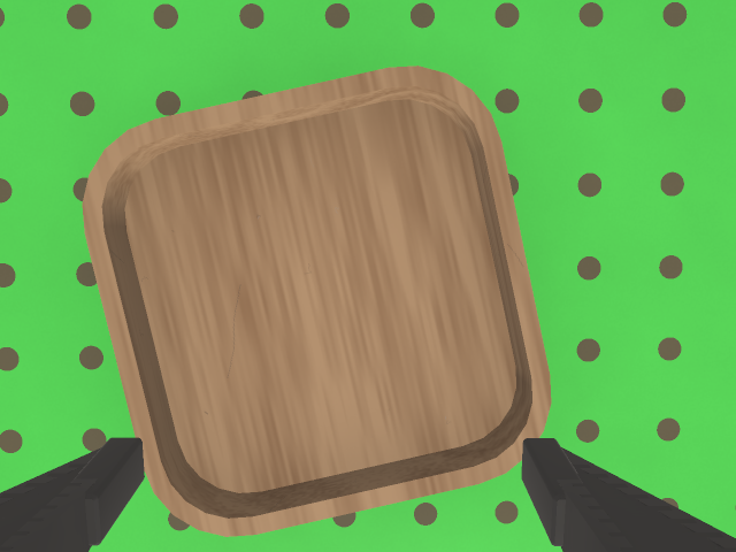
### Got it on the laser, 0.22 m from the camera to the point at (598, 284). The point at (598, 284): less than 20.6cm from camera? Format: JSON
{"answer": false}

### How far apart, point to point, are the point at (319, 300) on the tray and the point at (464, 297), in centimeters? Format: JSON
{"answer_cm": 4.6}

